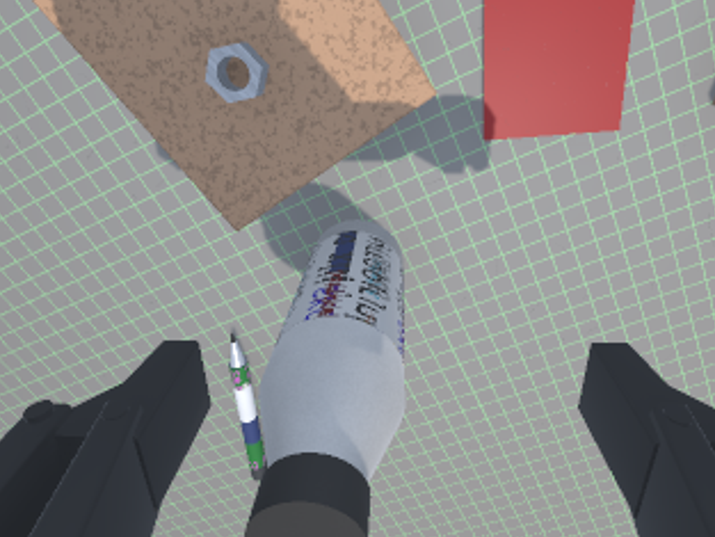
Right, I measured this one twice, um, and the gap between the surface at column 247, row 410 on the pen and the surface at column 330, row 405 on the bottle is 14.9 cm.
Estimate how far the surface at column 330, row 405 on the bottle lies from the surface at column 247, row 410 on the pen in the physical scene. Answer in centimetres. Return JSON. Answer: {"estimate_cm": 14.9}
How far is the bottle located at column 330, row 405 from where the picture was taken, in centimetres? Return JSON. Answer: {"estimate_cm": 11.1}
